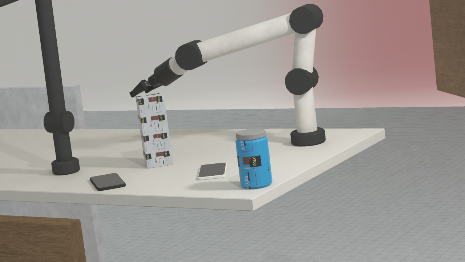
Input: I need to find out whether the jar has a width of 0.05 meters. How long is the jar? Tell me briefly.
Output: Looks like 0.14 meters.
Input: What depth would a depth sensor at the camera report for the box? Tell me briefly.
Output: It's 3.16 meters away.
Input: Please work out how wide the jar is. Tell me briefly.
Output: Something like 0.08 meters.
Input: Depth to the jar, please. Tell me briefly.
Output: Somewhere near 2.79 meters.
